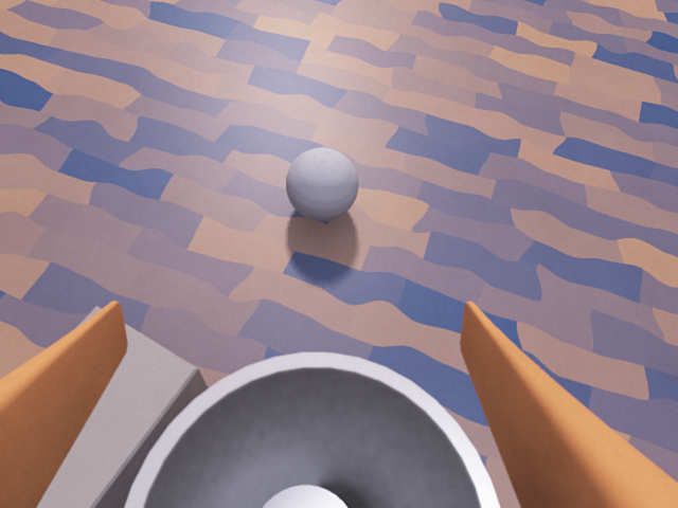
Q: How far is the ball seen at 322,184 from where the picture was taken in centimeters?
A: 22.5 centimeters
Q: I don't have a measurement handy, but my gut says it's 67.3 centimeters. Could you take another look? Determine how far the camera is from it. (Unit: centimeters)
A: 22.5 centimeters
